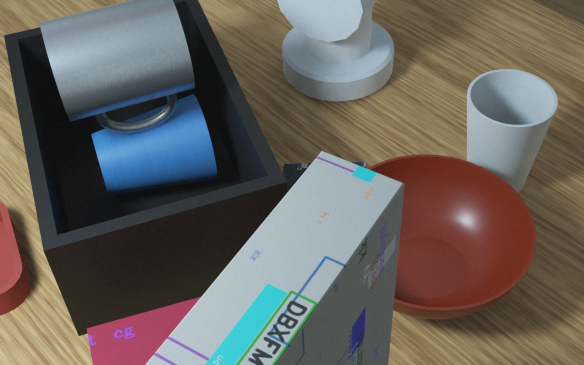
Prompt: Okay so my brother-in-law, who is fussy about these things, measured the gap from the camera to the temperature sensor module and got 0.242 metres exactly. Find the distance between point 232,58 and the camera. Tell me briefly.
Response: In camera coordinates, point 232,58 has a depth of 0.982 metres.

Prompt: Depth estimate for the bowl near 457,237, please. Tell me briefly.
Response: The bowl near 457,237 sits 0.772 metres from the camera.

